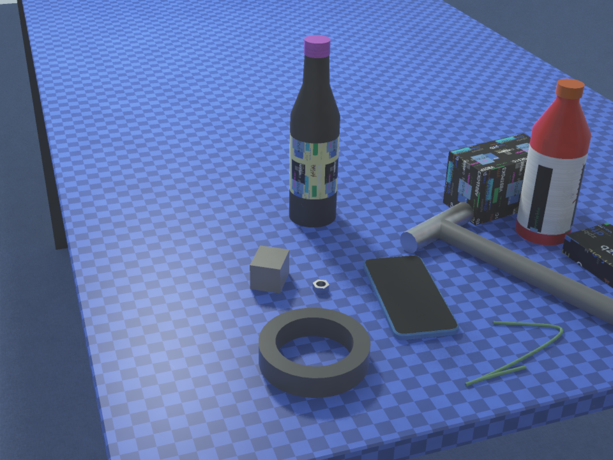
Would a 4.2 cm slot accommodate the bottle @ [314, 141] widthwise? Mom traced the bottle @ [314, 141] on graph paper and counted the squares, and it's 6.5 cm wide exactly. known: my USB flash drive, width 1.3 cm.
no

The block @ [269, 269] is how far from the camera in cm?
The camera is 101.8 cm from the block @ [269, 269].

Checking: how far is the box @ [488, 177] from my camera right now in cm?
That's 114.9 cm.

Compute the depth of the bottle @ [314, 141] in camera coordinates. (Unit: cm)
The camera is 110.3 cm from the bottle @ [314, 141].

